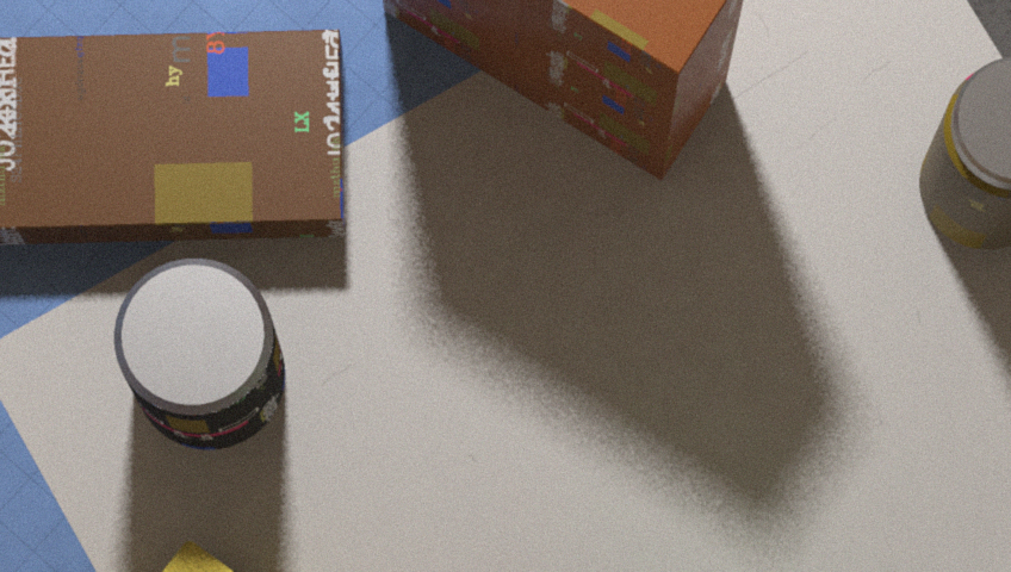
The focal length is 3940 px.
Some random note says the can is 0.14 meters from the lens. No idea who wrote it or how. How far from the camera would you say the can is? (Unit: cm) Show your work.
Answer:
Actual size: about 7.2 cm
Edges: (131, 389), (271, 319)
Size in the image = sqrt((271 - 131)^2 + (389 - 319)^2) = 157 px
Distance from the camera = focal length * actual size / size in the image = 3940 * 7.2 / 157 = 180.7 cm
